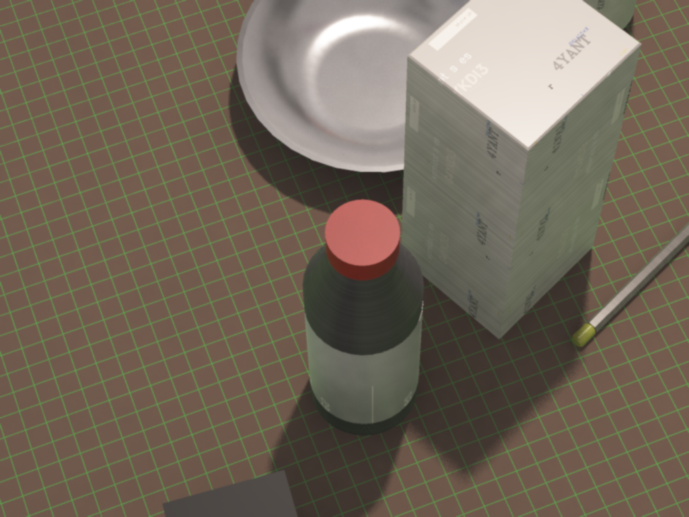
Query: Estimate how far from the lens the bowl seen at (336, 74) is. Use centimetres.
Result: 90.4 centimeters
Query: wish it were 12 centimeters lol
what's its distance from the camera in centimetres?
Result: 90.4 centimeters
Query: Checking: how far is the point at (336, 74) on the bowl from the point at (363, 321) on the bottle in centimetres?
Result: 22.8 centimeters
